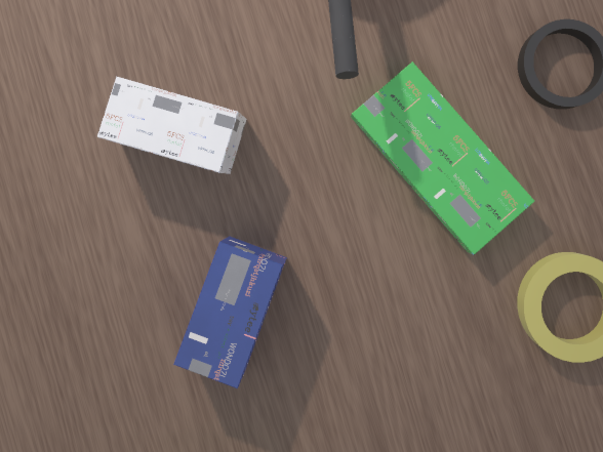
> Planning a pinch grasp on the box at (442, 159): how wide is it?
8.9 cm.
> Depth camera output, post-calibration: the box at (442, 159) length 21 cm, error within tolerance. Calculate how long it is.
21 cm.
